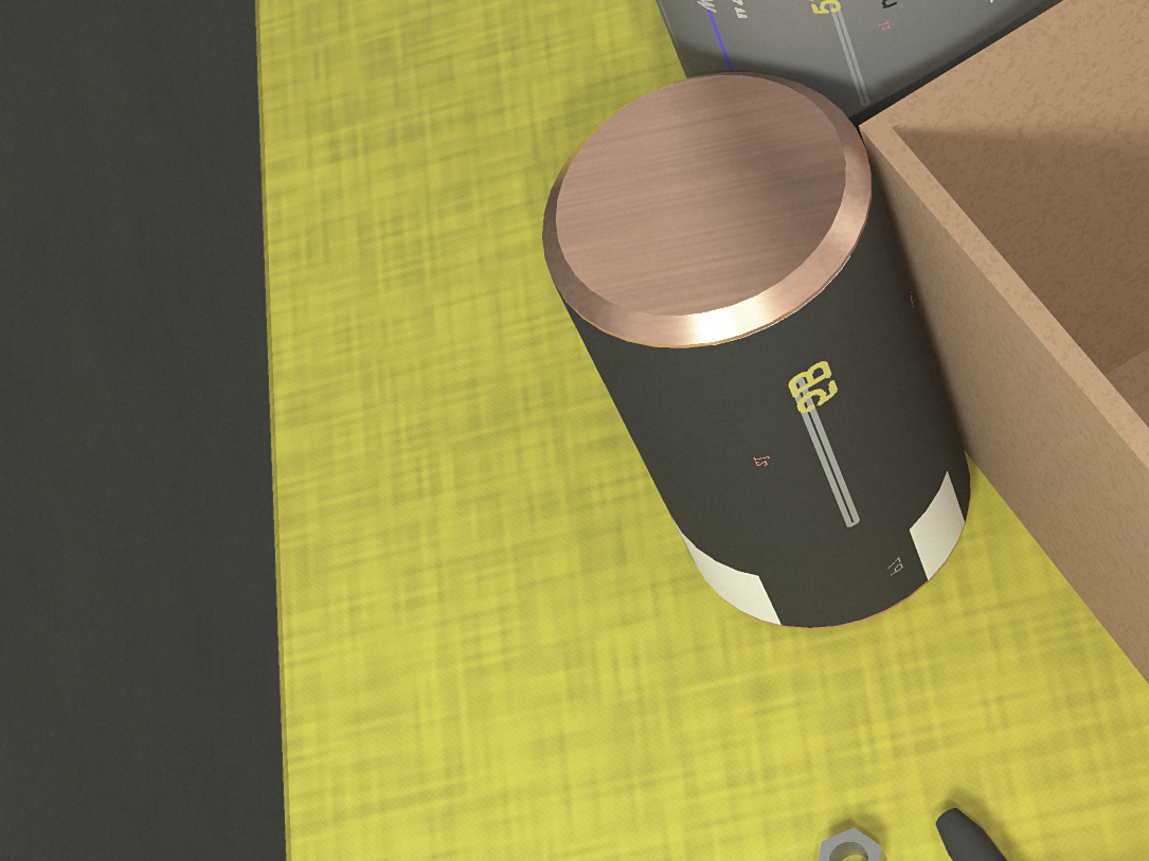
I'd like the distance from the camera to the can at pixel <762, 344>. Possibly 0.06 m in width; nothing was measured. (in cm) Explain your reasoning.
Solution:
Real size ≈ 6.4 cm
Opposite edges: (625, 423), (909, 281)
Size in pixels = √((909 - 625)² + (423 - 281)²) = 318 px
Focal length ≈ 2740 px
Distance = focal length × real size / size in pixels = 2740 × 6.4 / 318 = 55.1 cm
